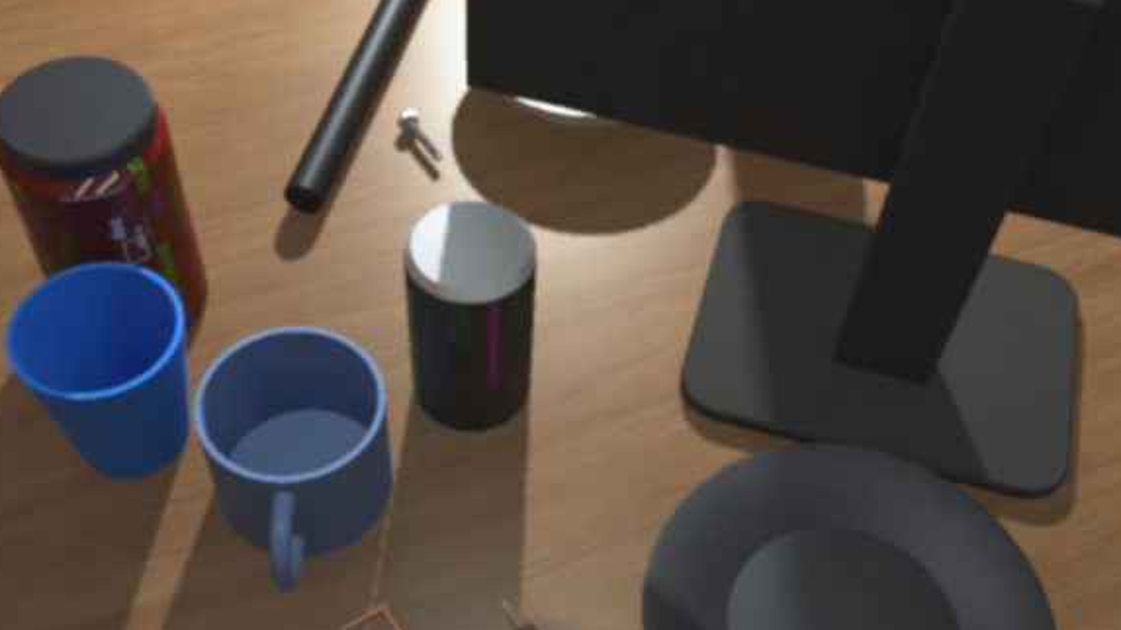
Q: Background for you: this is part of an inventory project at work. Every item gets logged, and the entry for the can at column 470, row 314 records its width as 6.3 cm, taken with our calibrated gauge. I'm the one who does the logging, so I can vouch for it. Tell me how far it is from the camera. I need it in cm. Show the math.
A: True size ≈ 6.3 cm (as stated)
Opposite edges: (407, 316), (533, 316)
Size in the image = 533 - 407 = 126 px
Focal length ≈ 1350 px
Depth = focal length · true size / size in the image = 1350 · 6.3 / 126 = 67.5 cm
